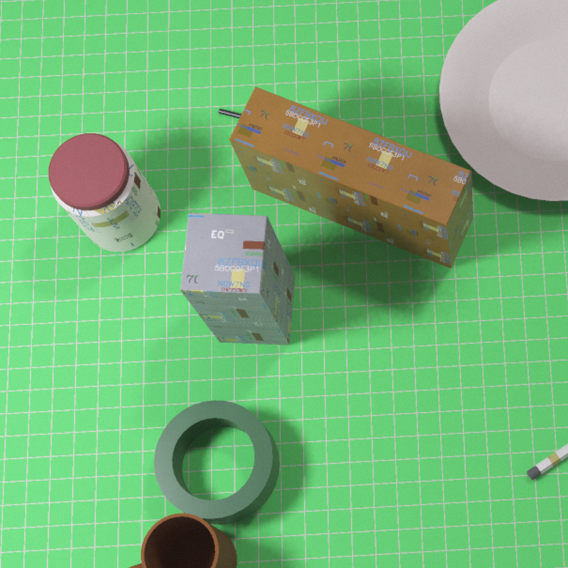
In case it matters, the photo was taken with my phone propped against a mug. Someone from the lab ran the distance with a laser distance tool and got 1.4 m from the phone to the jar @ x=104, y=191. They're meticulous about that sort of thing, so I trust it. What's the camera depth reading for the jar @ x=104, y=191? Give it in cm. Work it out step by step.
Depth = 140.0 cm (your figure)
So the depth is 140.0 cm.
